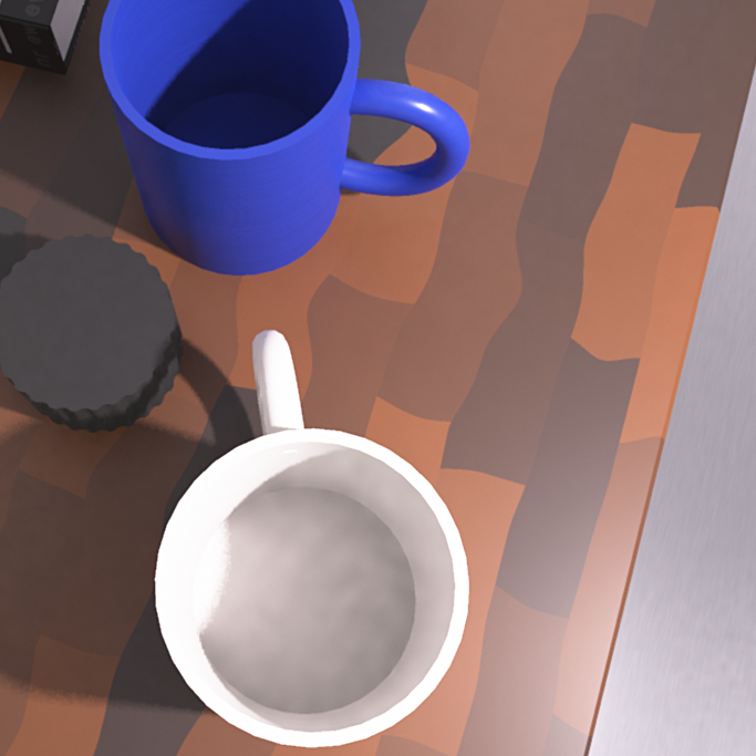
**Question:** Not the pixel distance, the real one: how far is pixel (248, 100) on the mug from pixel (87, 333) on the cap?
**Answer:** Close to 110 millimeters.

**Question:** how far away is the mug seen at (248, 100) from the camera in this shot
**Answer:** The mug seen at (248, 100) sits about 366 millimeters away.

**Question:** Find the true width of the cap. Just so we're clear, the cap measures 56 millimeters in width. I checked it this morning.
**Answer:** According to the information above, 56 millimeters.

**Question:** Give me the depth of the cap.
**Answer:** 317 millimeters.

